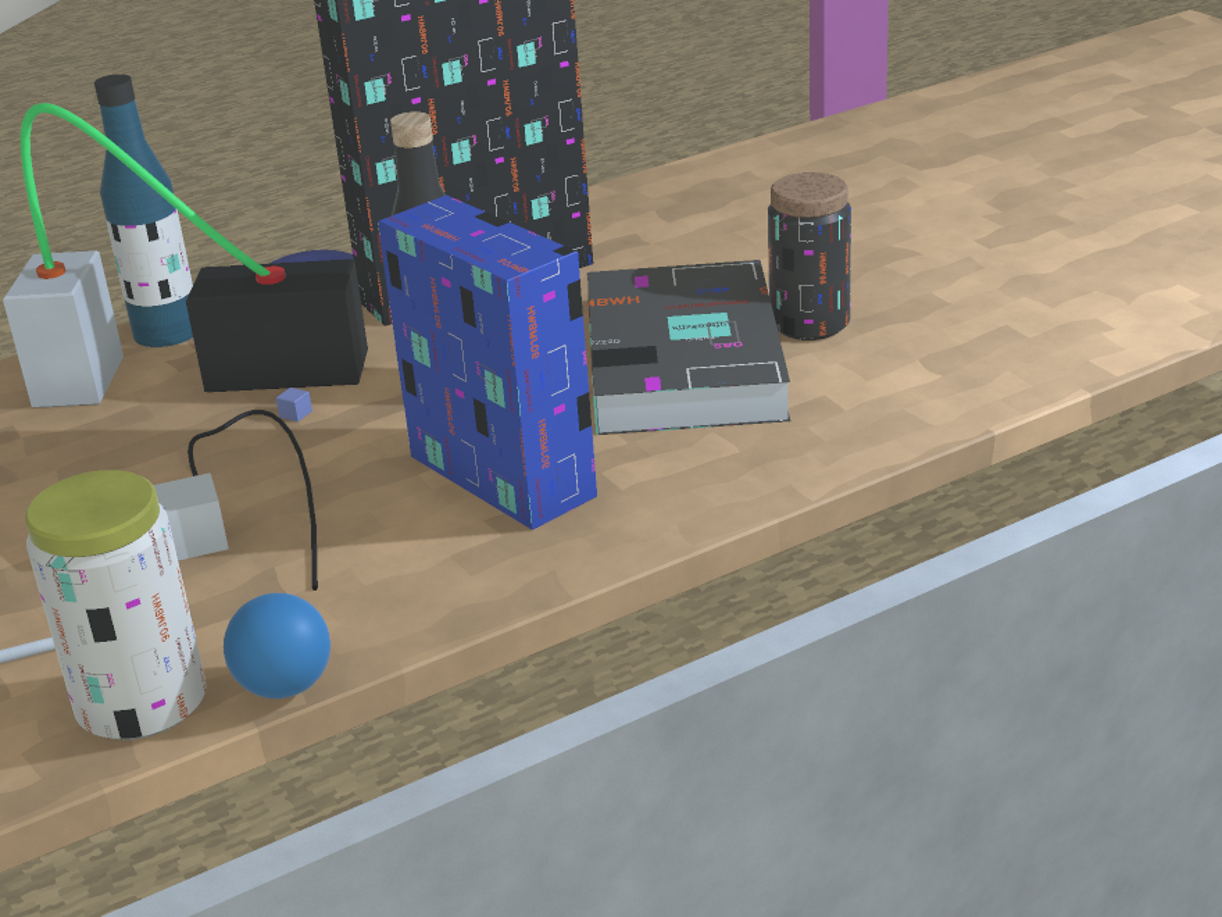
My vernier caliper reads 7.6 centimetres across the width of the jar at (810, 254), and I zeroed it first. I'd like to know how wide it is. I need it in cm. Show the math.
Real span ≈ 7.6 cm, as given
So the width is 7.6 cm.
